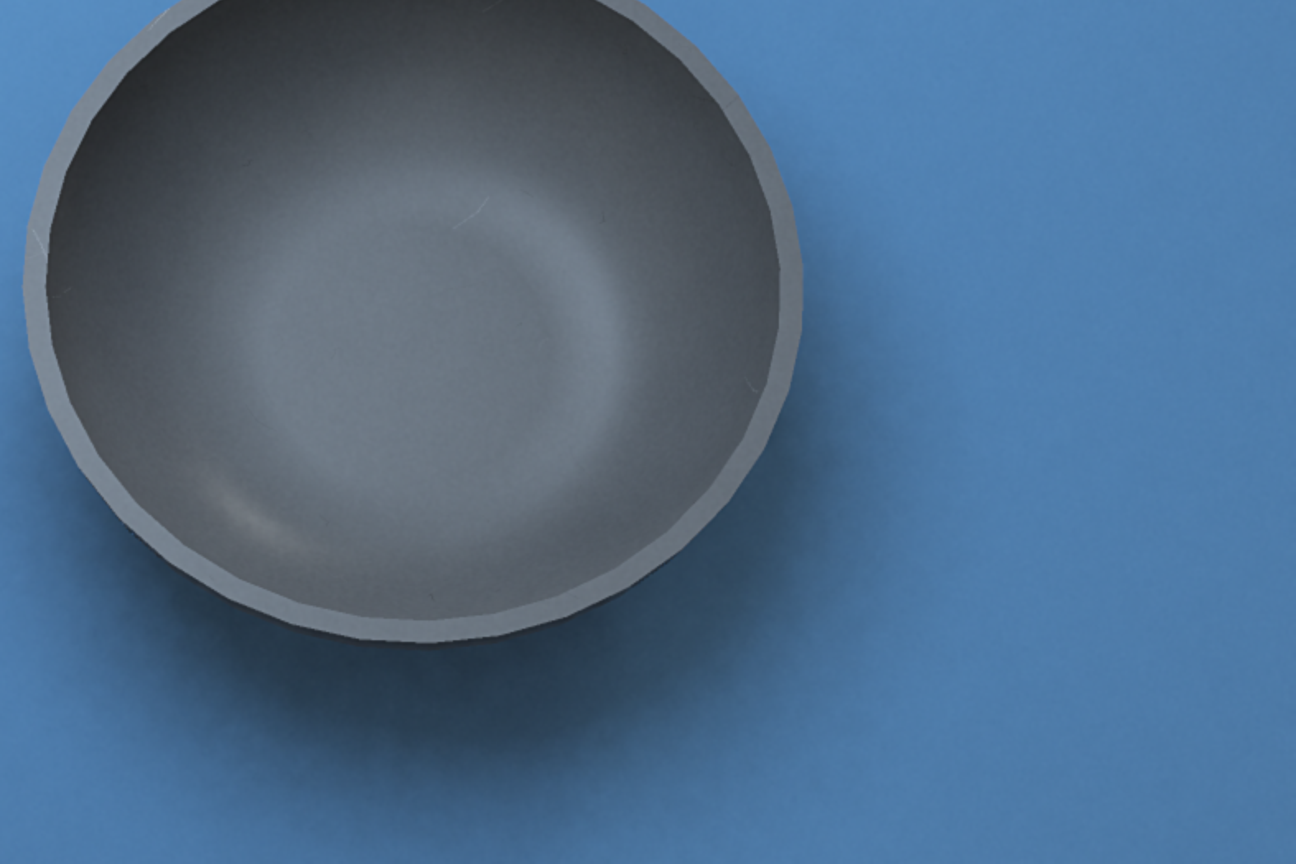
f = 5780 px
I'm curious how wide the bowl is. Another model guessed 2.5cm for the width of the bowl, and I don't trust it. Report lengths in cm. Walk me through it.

Depth ≈ 75.2 cm
Endpoints: (148, 25), (678, 554)
Apparent span = √((678 − 148)² + (554 − 25)²) = 749 px
Real span = depth × apparent span ÷ focal length = 75.2 × 749 ÷ 5780 = 9.7 cm
